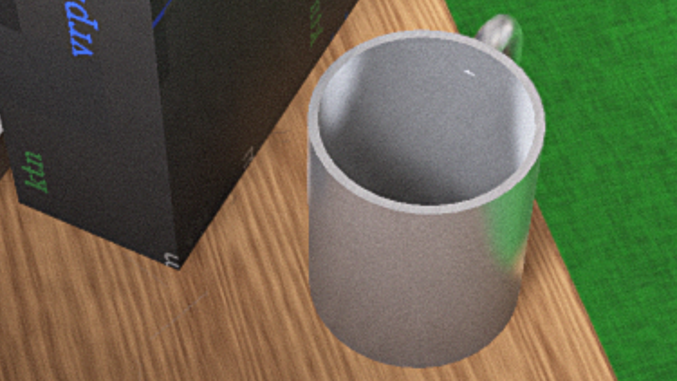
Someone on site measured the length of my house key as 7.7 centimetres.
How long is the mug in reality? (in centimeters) 11 centimetres
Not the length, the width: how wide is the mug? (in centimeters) 6.8 centimetres
